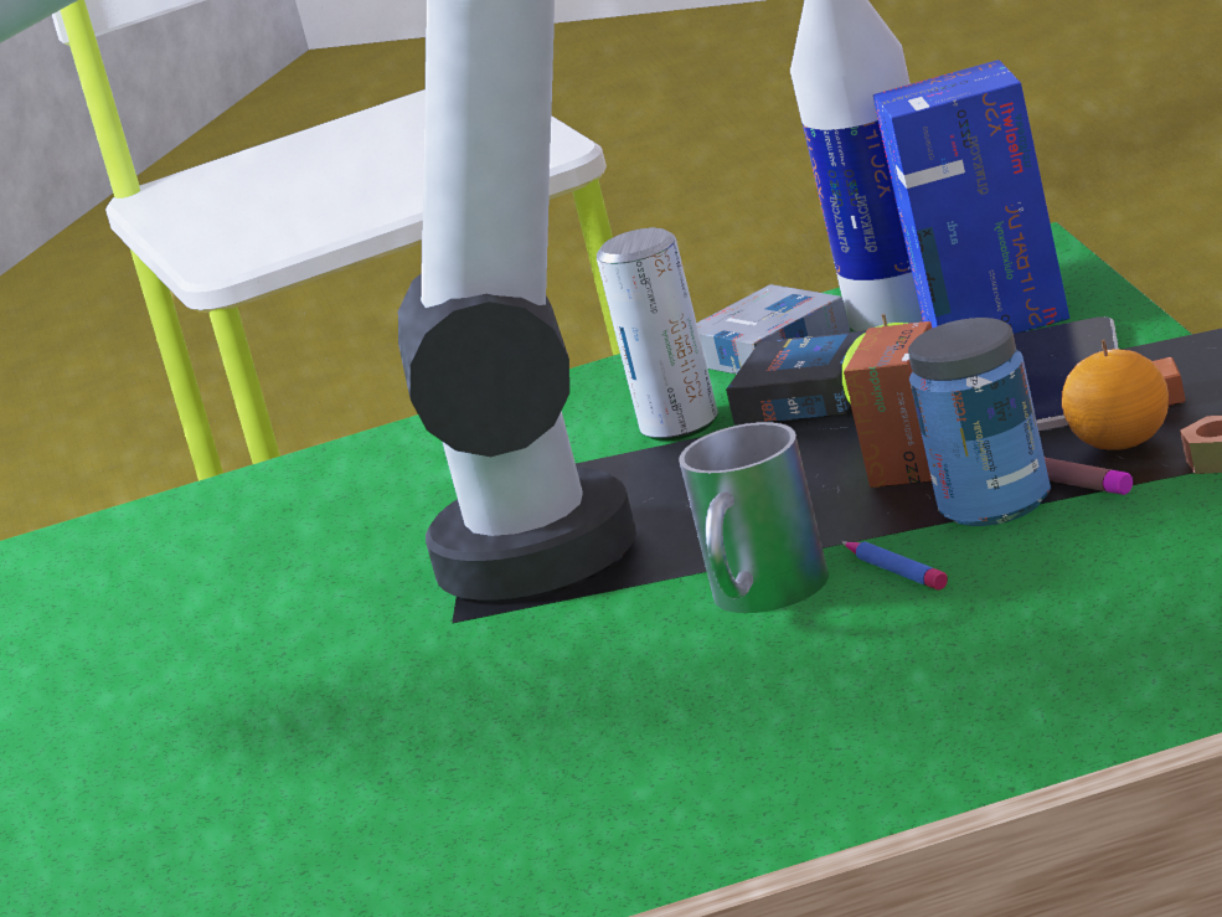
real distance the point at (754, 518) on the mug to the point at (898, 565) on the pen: 0.09 metres
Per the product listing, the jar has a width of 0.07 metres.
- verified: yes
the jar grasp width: 0.07 metres
